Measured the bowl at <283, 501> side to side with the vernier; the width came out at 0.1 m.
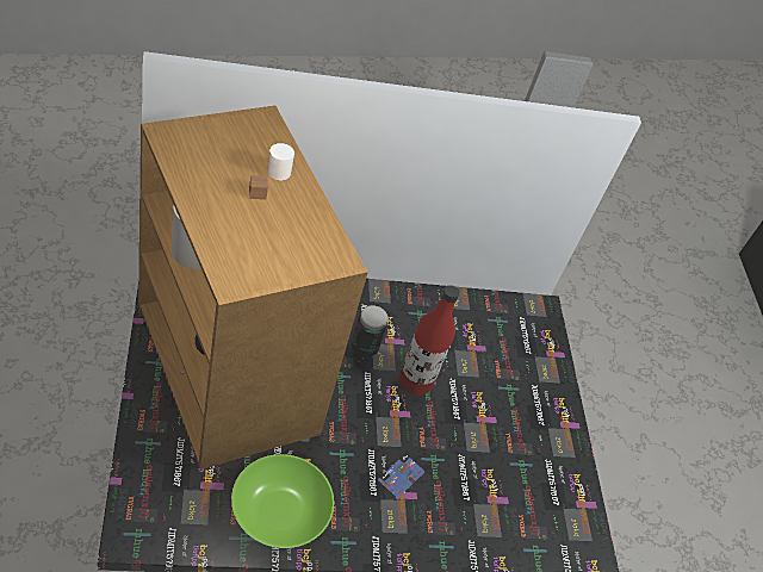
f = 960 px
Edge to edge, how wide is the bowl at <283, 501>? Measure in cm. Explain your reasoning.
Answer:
Actual size = 10.0 cm, as given
Answer: 10.0 cm
